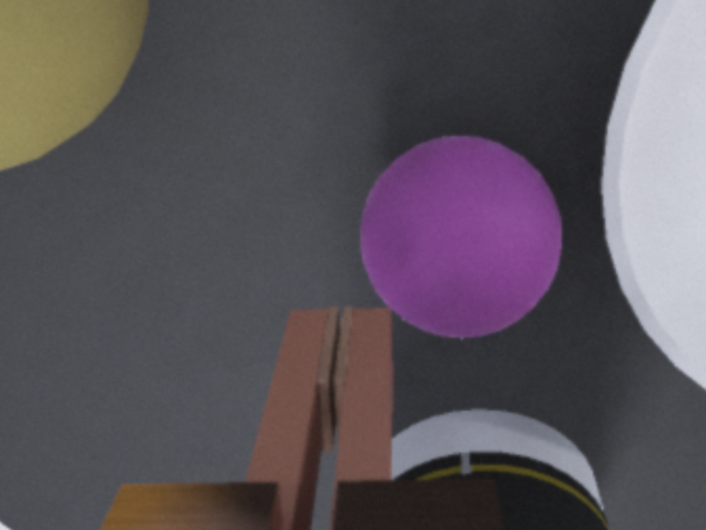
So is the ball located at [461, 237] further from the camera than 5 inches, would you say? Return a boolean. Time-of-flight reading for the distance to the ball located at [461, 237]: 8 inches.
true

